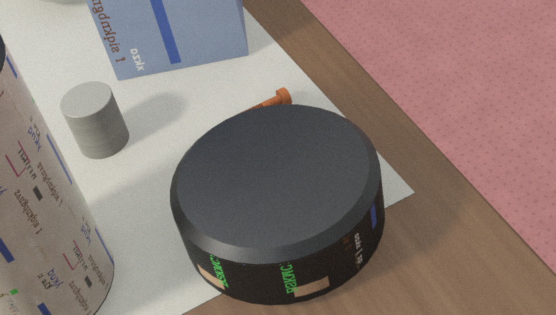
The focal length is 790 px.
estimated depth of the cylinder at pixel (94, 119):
37 cm
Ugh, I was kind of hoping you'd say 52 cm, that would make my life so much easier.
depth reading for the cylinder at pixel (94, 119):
37 cm
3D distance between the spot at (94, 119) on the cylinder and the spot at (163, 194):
5 cm
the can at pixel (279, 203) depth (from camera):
30 cm
